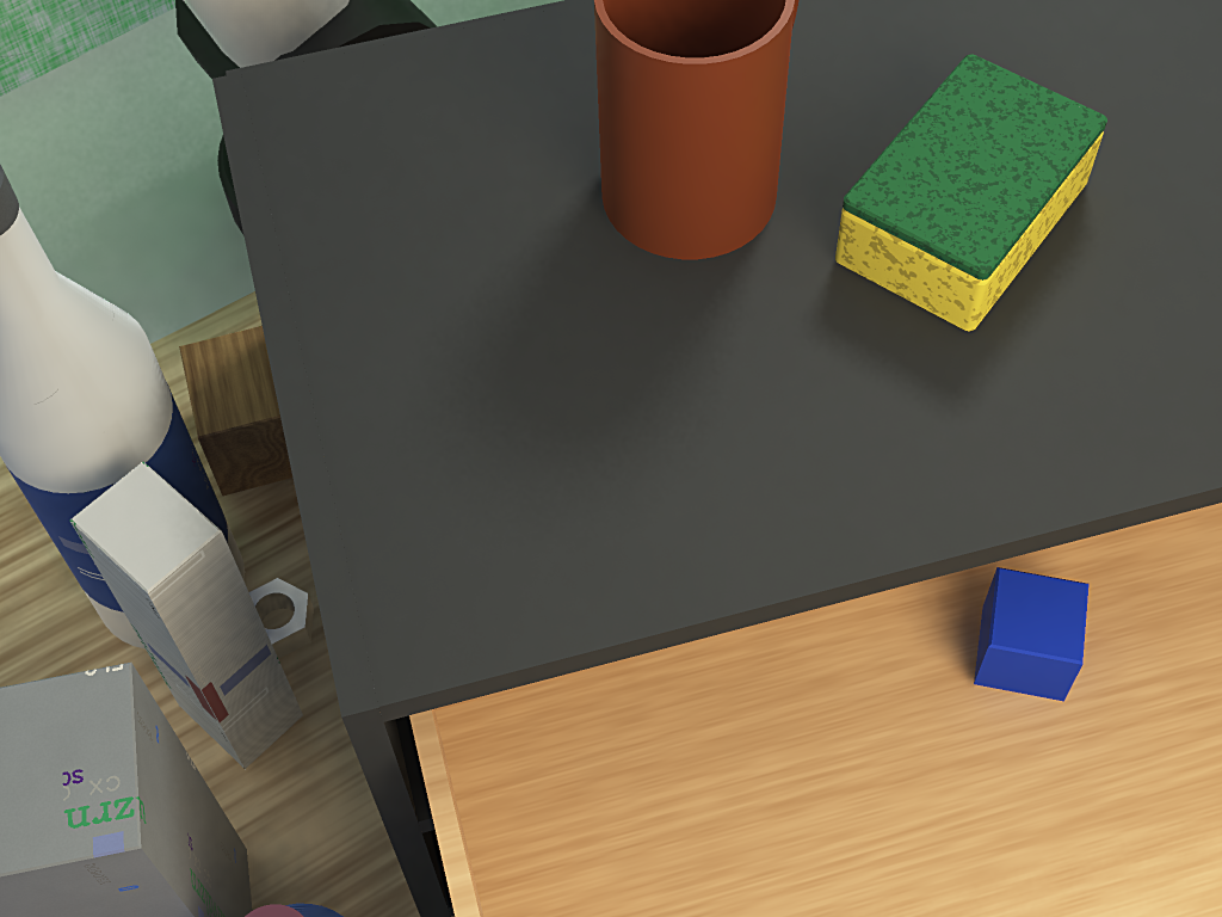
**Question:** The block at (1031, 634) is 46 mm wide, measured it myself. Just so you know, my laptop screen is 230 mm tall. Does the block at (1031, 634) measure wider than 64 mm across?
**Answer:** No.

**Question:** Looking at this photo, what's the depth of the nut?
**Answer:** 969 mm.

